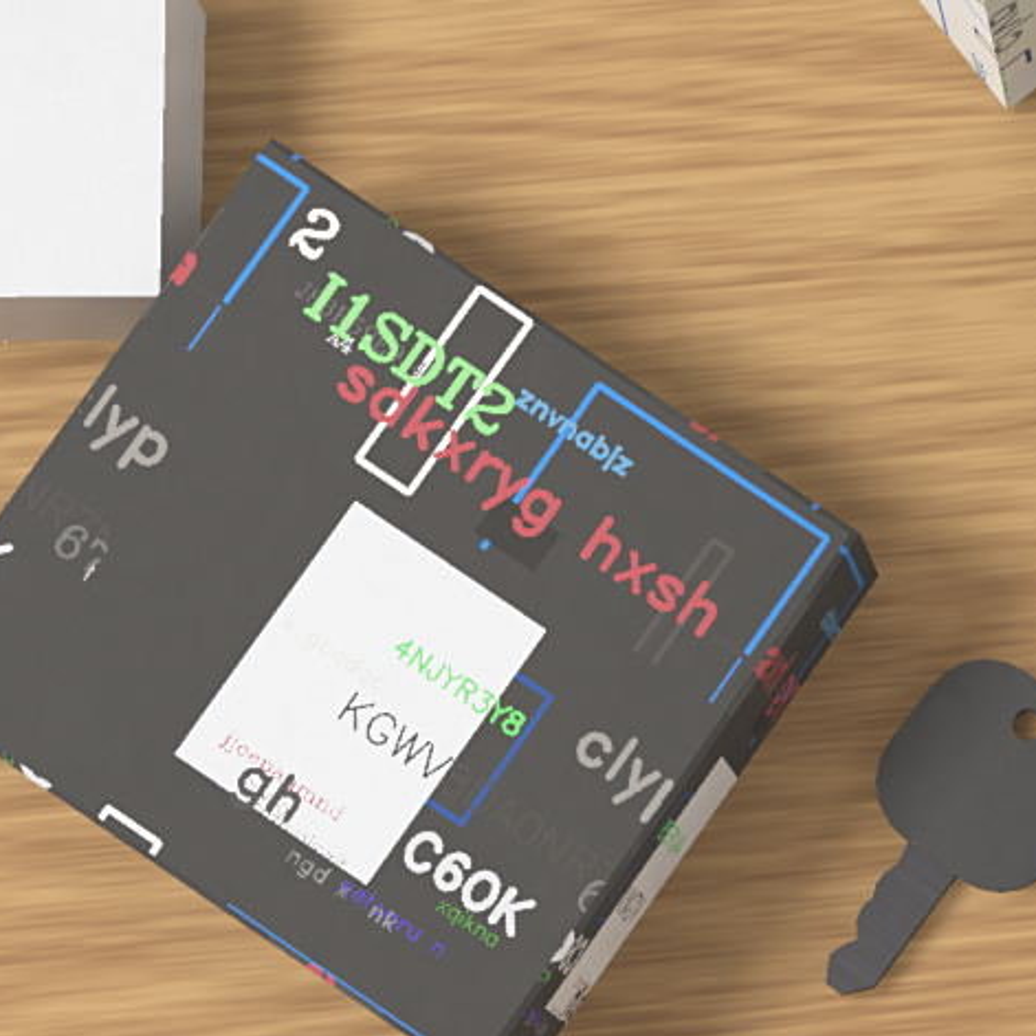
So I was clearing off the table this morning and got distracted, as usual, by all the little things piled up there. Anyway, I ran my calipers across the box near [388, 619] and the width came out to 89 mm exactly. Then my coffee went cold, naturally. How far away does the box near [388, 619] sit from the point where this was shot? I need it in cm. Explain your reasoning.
Physical size ≈ 8.9 cm (as stated)
Endpoints: (78, 405), (701, 831)
Size in pixels = √((701 − 78)² + (831 − 405)²) = 755 px
Focal length ≈ 5750 px
Distance = focal length × physical size ÷ size in pixels = 5750 × 8.9 ÷ 755 = 67.8 cm
